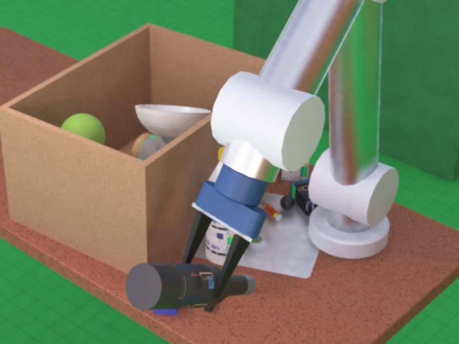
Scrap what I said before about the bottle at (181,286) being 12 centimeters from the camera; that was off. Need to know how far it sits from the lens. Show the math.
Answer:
Real size ≈ 5.8 cm
Edge pixels: (190, 263), (190, 308)
Apparent size = 308 − 263 = 45 px
Focal length ≈ 1050 px
Depth = focal length × real size / apparent size = 1050 × 5.8 / 45 = 135.3 cm
